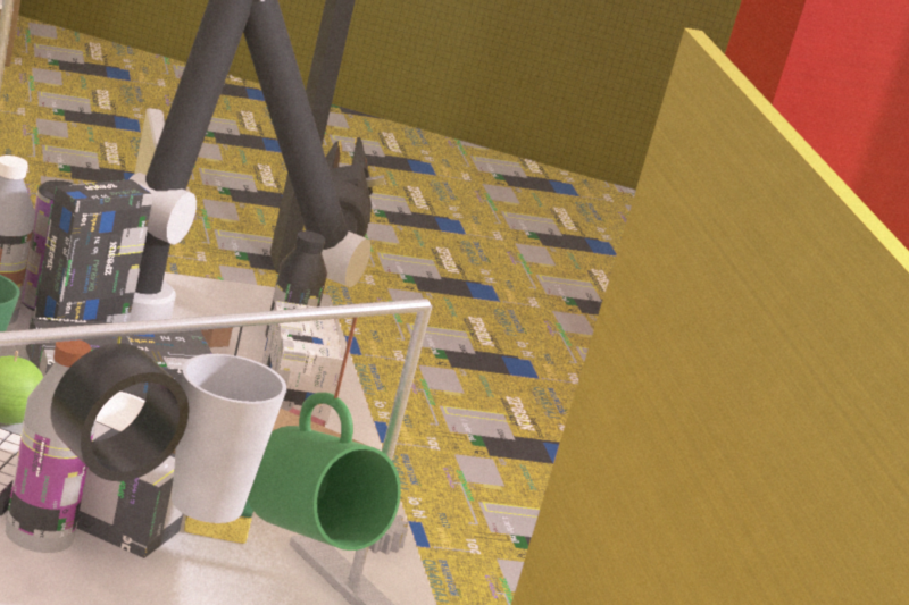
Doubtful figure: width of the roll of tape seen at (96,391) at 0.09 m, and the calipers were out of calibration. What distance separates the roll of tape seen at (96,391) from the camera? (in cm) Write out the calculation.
Real size ≈ 10.5 cm
Opposite edges: (72, 364), (166, 459)
Size in pixels = √((166 − 72)² + (459 − 364)²) = 134 px
Focal length ≈ 2190 px
Depth = focal length × real size ÷ size in pixels = 2190 × 10.5 ÷ 134 = 171.6 cm
